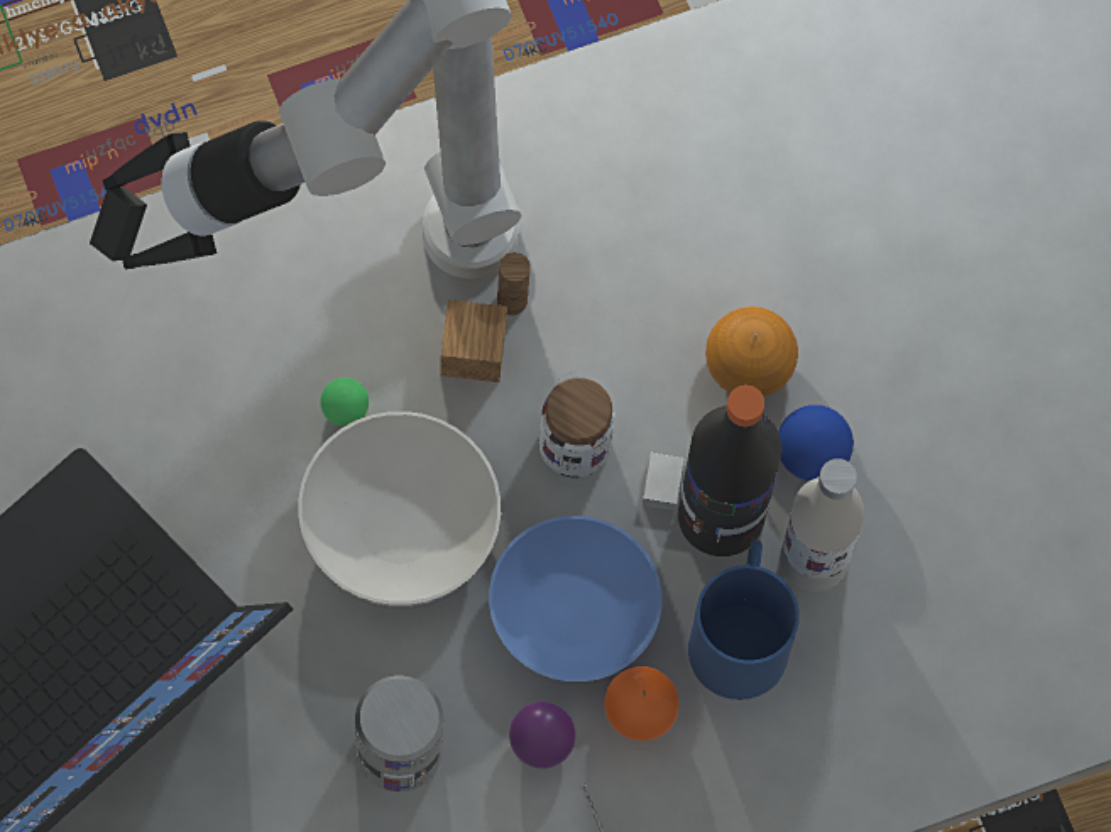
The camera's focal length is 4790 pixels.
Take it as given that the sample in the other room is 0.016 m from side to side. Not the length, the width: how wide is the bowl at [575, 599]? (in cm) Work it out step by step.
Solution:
Depth ≈ 411.5 cm
Edge pixels: (489, 598), (660, 598)
Span in pixels = 660 - 489 = 171 px
True span = depth × span in pixels / focal length = 411.5 × 171 / 4790 = 14.7 cm
